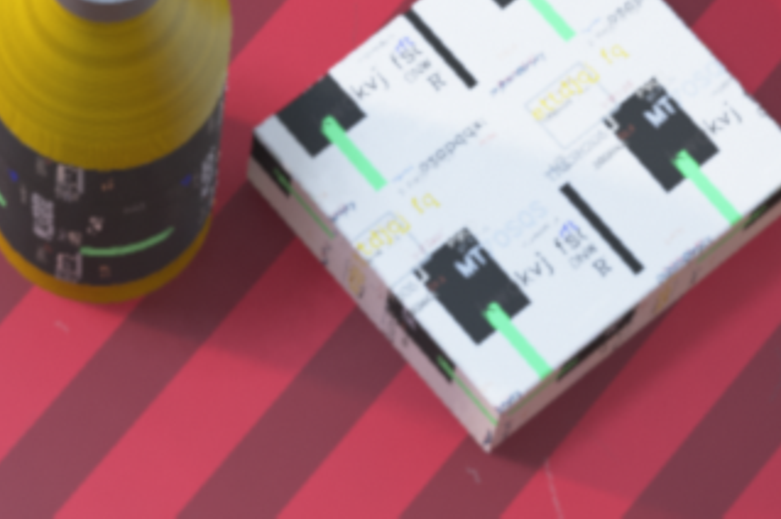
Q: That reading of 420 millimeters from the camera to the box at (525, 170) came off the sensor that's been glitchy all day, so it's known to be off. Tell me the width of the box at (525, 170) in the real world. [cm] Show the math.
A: Depth ≈ 120.2 cm
Edges: (358, 301), (689, 32)
Size in pixels = √((689 - 358)² + (301 - 32)²) = 427 px
Focal length ≈ 4720 px
Actual size = depth · size in pixels / focal length = 120.2 · 427 / 4720 = 10.9 cm
